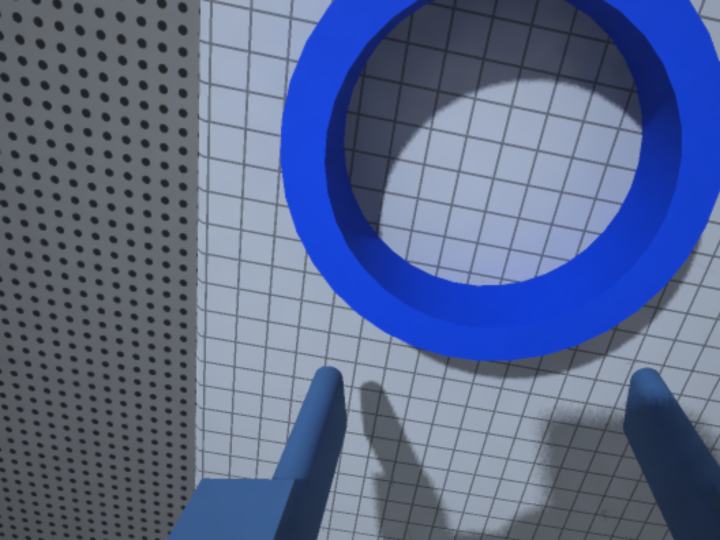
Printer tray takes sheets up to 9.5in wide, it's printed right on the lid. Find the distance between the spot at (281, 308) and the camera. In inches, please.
6.3in.
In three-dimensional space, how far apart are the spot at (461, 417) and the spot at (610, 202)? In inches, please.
3.2in.
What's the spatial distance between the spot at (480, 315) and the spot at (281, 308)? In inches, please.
2.4in.
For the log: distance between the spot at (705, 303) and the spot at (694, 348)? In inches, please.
0.6in.
